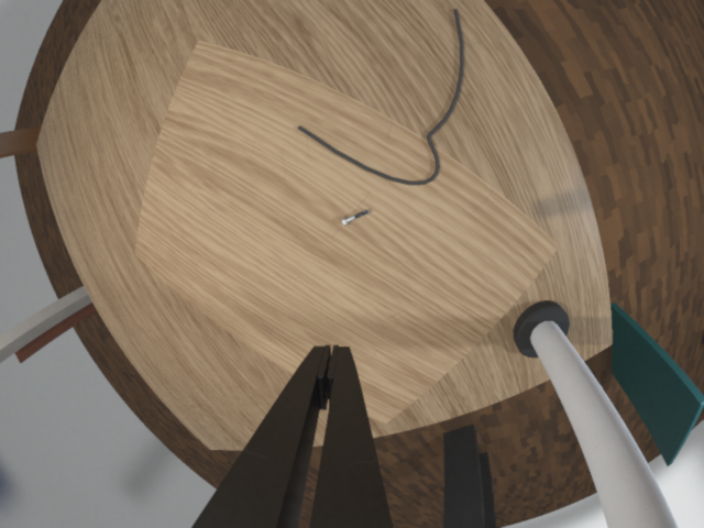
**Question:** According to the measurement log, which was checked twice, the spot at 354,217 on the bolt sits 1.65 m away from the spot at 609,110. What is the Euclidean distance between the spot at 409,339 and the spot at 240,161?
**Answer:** 0.41 m

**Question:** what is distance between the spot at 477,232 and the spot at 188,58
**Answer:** 0.59 m

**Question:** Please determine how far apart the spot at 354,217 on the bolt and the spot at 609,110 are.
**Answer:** 1.65 m

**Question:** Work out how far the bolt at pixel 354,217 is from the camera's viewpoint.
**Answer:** 0.39 m

